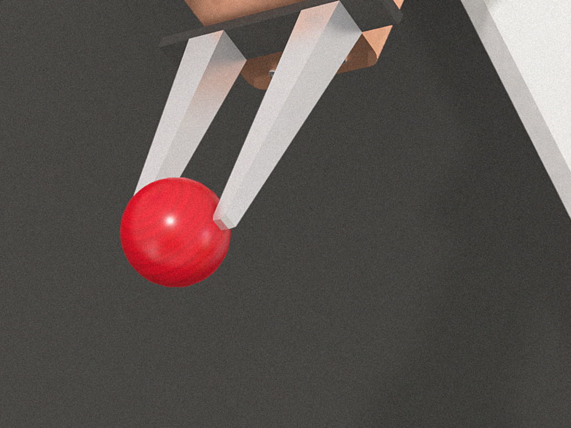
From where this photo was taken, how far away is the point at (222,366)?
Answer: 1502 millimetres
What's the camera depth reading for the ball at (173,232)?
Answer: 620 millimetres
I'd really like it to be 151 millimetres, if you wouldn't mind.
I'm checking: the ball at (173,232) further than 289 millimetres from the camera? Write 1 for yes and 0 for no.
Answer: 1
